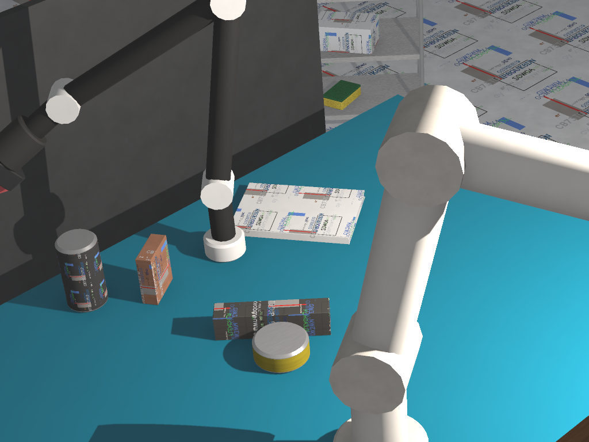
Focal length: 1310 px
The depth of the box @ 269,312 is 1.99 m.
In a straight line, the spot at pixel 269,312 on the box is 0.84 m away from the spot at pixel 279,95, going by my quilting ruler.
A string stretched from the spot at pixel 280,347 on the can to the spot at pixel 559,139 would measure 1.95 m.
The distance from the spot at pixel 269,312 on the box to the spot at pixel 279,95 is 0.84 m.
